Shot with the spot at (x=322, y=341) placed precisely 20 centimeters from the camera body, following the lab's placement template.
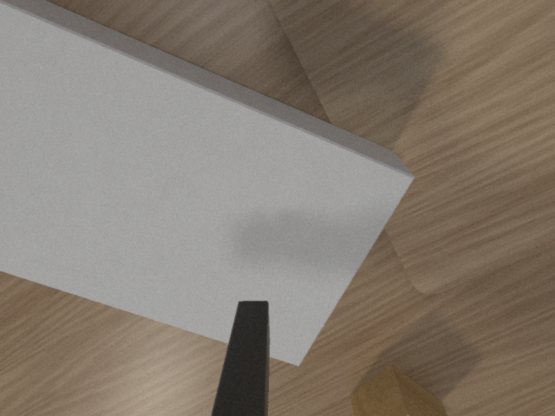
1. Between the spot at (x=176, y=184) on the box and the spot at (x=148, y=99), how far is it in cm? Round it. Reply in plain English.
Straight line: 3 centimeters.
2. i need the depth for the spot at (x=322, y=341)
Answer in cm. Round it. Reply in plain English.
That's given as 20 centimeters.
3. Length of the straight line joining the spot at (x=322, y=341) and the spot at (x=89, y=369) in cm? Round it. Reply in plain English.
12 centimeters
